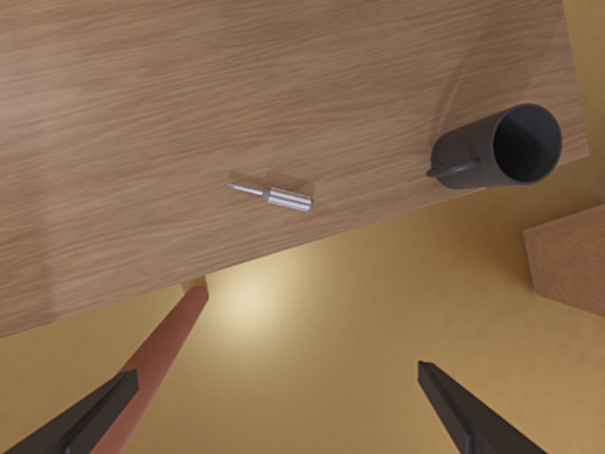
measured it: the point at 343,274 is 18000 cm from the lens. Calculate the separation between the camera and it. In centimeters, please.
18000 cm can't be right. It looks like about 129.7 cm.
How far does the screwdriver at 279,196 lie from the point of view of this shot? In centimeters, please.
approximately 38.8 cm
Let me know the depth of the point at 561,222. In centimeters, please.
approximately 133.9 cm
